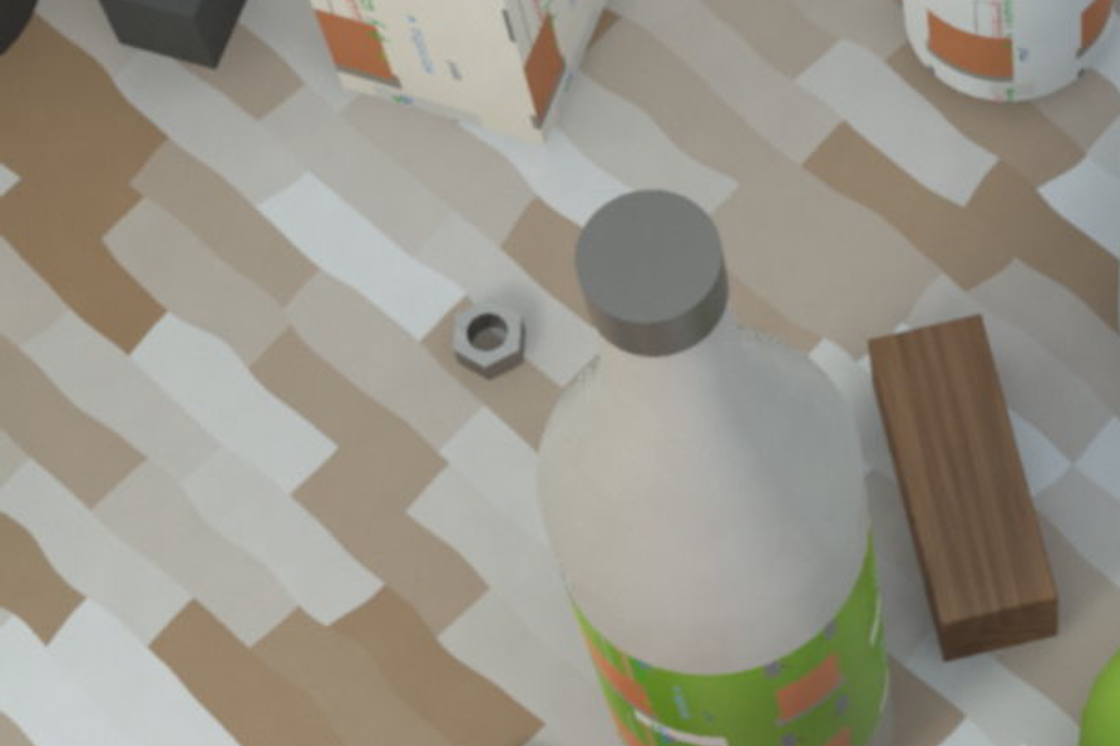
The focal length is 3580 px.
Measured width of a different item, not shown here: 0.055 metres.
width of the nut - 0.022 metres
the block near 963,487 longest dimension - 0.093 metres
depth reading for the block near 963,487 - 0.994 metres
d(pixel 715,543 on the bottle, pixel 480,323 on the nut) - 0.268 metres
